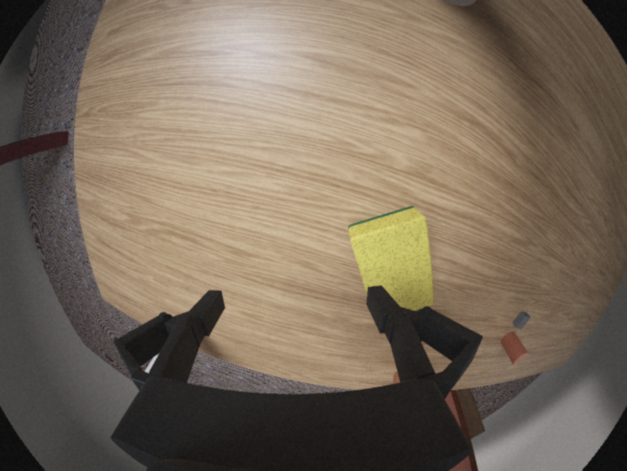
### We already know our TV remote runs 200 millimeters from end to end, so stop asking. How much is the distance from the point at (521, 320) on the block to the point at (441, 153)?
about 355 millimeters

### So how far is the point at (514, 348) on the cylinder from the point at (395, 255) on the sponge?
about 364 millimeters

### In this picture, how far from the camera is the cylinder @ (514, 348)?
about 258 millimeters

